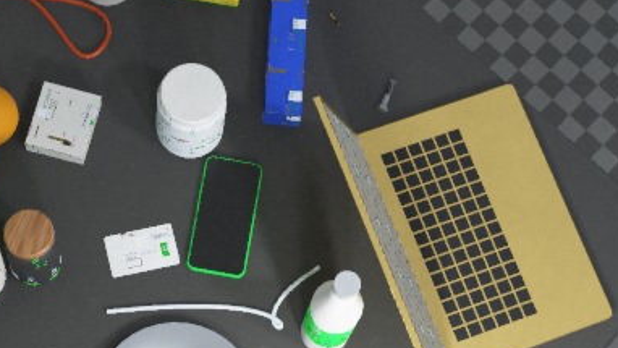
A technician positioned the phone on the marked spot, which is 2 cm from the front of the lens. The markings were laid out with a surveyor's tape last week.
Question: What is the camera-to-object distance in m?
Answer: 2 cm can't be right. It looks like about 2 m.

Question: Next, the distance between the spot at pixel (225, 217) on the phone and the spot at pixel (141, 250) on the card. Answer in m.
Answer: 0.1 m

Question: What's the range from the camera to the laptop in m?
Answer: 2 m

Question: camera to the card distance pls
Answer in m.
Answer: 1.9 m

